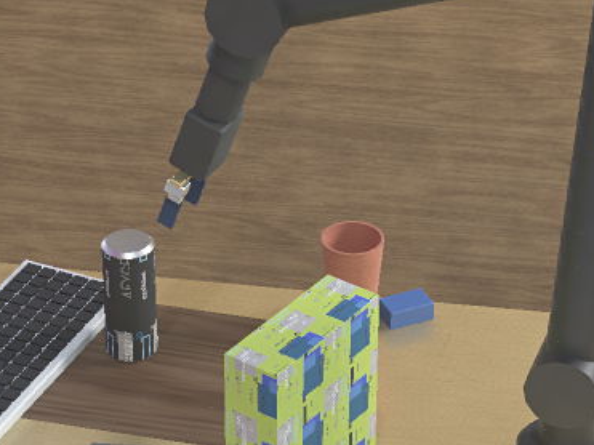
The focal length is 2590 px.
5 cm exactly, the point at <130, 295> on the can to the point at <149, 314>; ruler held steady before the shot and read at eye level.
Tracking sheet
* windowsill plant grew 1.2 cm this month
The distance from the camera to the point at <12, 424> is 354 cm.
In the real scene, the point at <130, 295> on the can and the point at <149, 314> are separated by 5 cm, point to point.
